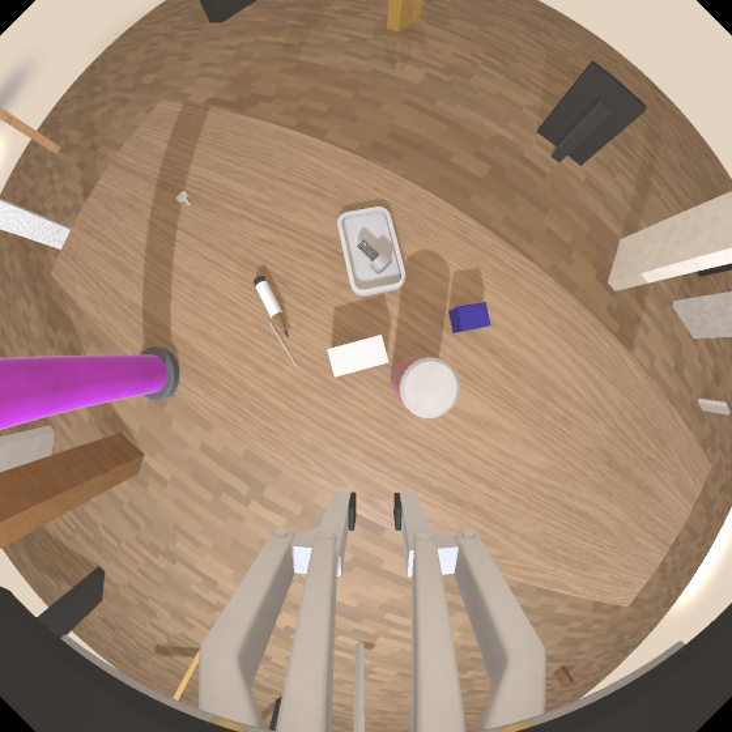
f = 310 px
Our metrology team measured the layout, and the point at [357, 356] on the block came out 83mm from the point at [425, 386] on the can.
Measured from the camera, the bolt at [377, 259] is 307mm away.
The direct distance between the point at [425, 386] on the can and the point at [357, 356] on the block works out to 83mm.
